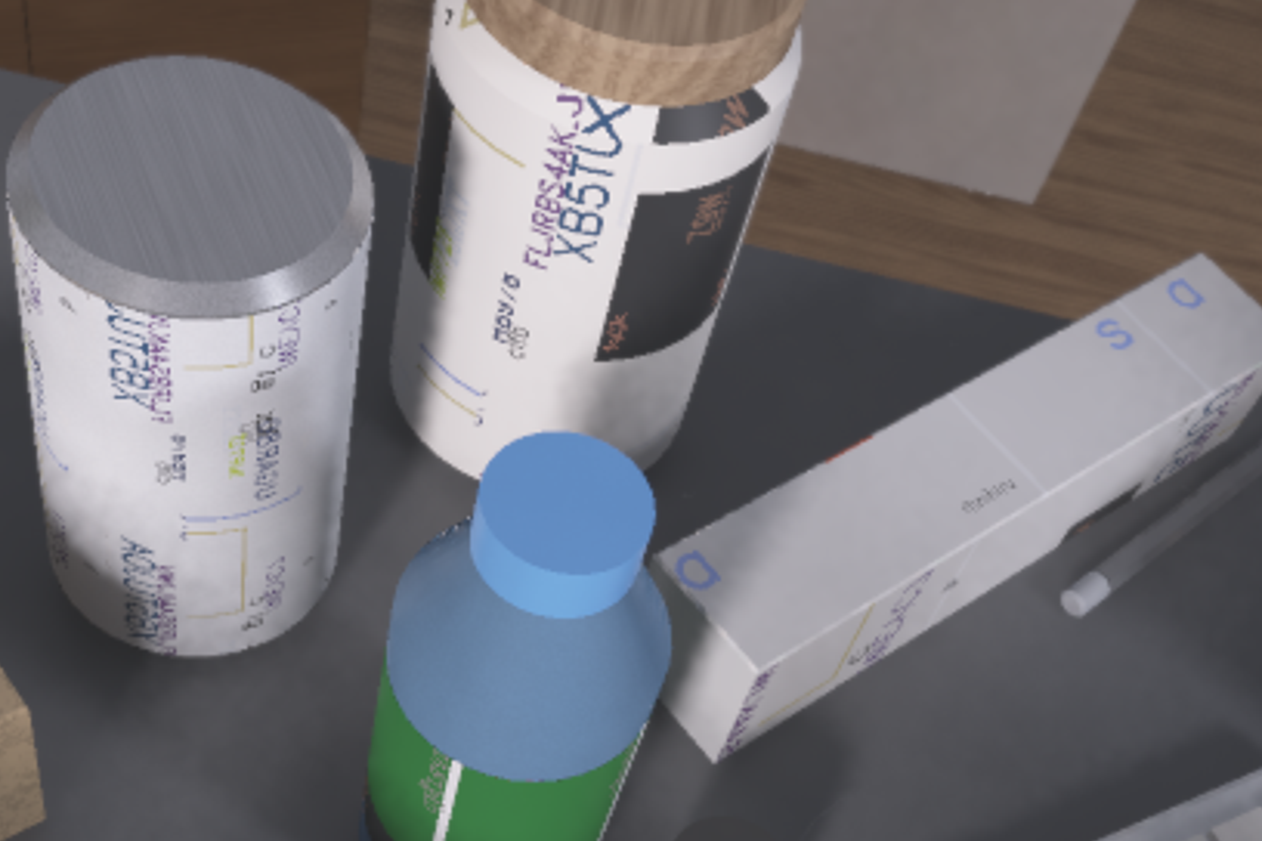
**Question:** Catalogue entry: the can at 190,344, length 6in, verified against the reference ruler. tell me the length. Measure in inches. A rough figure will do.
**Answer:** It's 6in long.

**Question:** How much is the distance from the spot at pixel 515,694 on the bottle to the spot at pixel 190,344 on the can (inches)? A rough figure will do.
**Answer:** Straight line: 4in.

